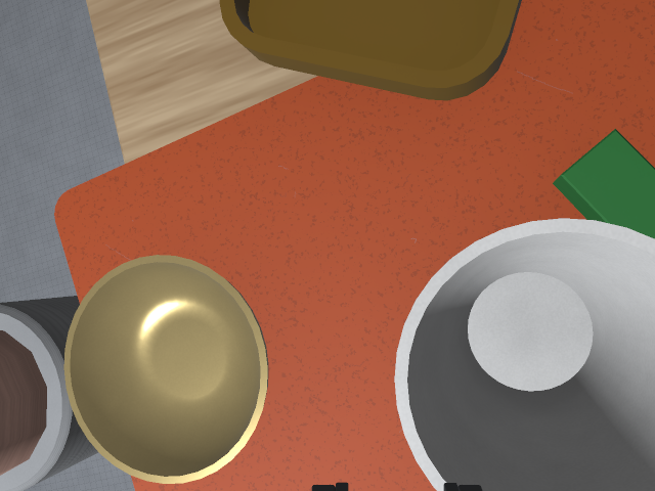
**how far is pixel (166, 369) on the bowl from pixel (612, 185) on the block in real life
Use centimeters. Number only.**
19.9

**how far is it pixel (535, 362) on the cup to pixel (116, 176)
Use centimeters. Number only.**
20.5

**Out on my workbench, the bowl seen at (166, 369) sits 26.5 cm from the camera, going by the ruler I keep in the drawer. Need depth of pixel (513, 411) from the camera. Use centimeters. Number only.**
20.1

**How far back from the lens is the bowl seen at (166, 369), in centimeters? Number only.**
26.5

